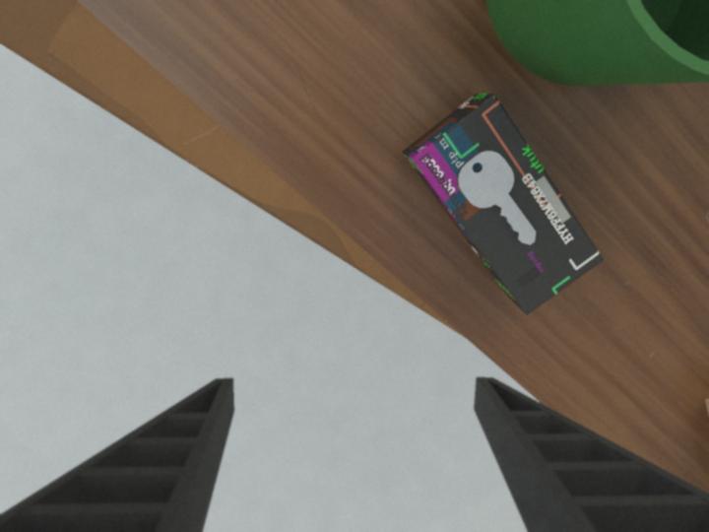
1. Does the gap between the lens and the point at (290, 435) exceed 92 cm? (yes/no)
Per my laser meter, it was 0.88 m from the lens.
No
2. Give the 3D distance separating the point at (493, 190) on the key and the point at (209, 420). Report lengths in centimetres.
15 cm
